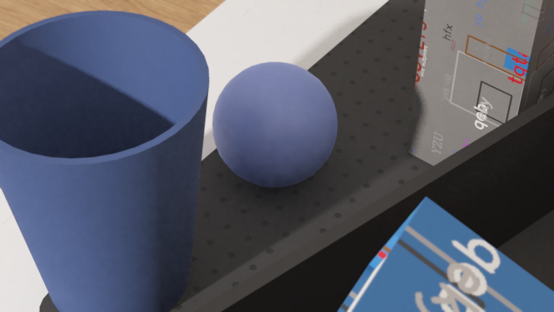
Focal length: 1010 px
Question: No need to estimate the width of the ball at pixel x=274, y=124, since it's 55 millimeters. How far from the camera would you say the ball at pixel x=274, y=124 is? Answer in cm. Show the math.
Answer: Real size = 5.5 cm (as stated)
Edges: (212, 124), (337, 124)
Size in the image = 337 − 212 = 125 px
Distance from the camera = focal length × real size / size in the image = 1010 × 5.5 / 125 = 44.4 cm
